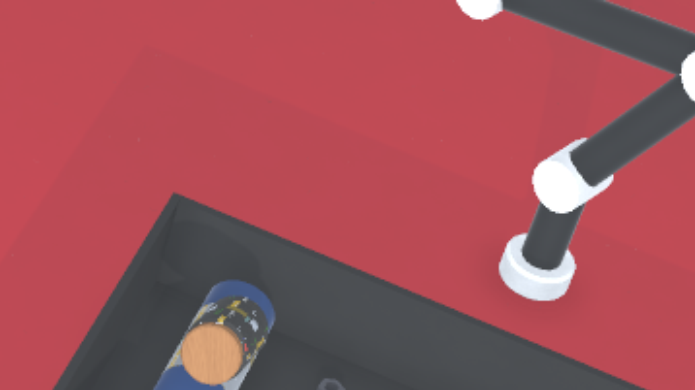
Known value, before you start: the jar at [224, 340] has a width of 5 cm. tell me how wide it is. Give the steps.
Physical size ≈ 5.0 cm, as given
Answer: 5.0 cm
